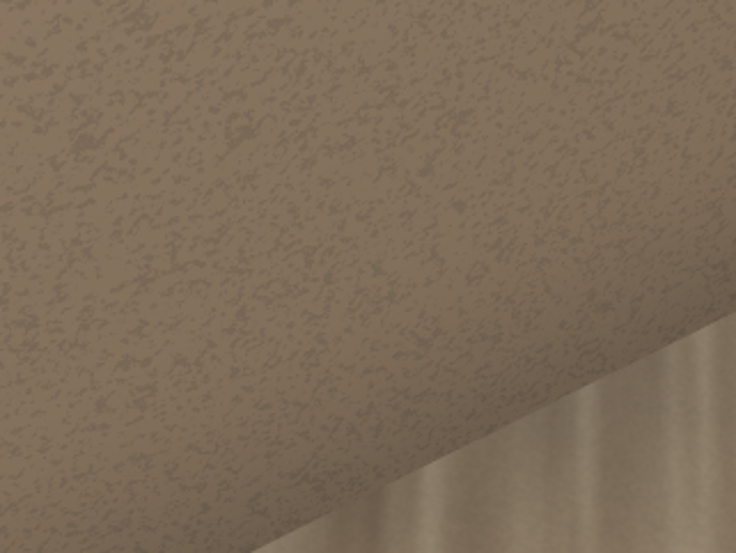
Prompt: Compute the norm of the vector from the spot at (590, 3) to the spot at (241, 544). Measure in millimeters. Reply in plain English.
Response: ~76 mm

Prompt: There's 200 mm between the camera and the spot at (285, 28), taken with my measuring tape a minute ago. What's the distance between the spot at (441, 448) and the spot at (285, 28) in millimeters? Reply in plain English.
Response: It comes to 79 mm.

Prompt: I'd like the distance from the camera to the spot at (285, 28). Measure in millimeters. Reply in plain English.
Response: From what you told me, 200 mm.

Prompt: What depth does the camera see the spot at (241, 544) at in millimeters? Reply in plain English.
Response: The camera is 259 mm from the spot at (241, 544).

